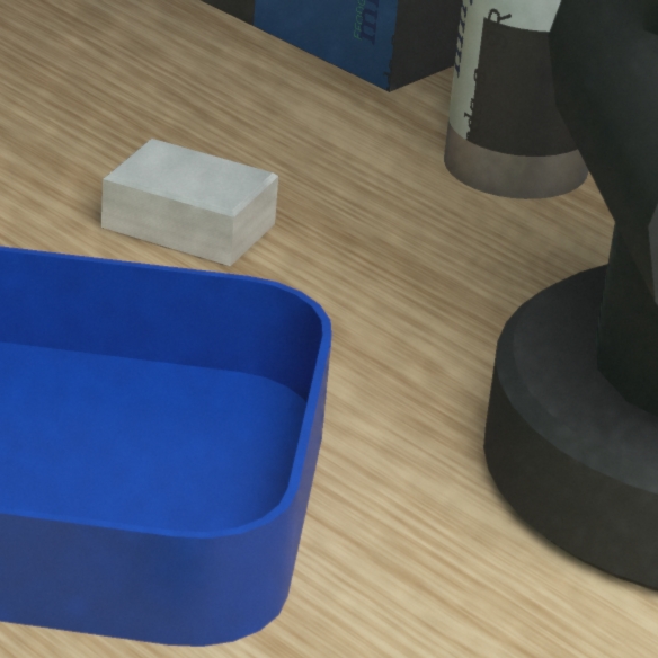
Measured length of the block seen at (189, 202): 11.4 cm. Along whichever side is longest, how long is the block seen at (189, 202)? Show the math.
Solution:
Real size = 11.4 cm (given)
No estimate is needed, so the answer is 11.4 cm.
